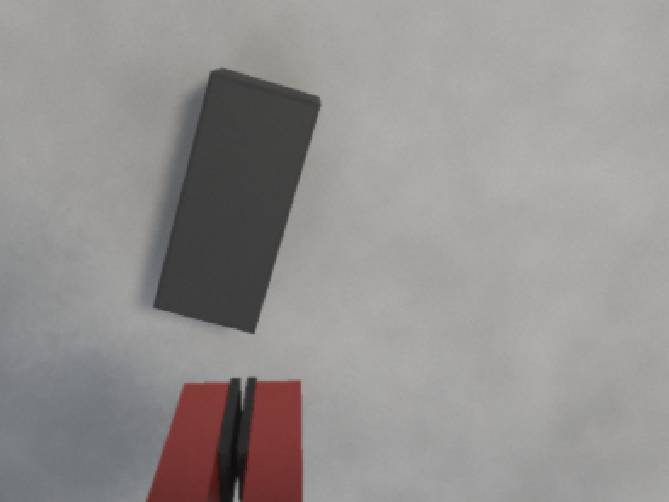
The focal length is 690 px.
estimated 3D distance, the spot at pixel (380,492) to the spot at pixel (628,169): 6.3 inches.
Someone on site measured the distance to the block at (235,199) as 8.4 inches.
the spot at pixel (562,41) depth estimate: 9.3 inches.
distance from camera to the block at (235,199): 8.4 inches.
